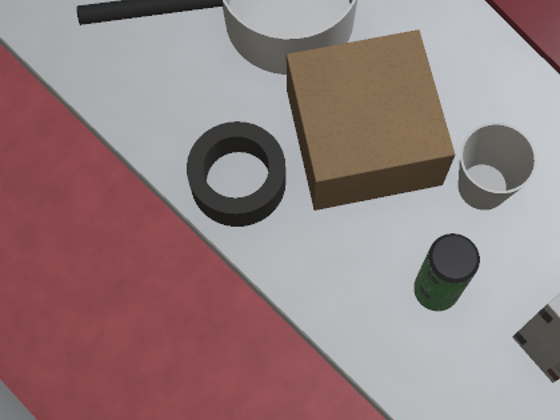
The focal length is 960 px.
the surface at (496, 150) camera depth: 111.3 cm
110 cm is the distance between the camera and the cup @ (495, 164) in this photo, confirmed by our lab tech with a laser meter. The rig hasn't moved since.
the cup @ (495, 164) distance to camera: 110 cm
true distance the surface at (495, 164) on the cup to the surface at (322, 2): 29.5 cm
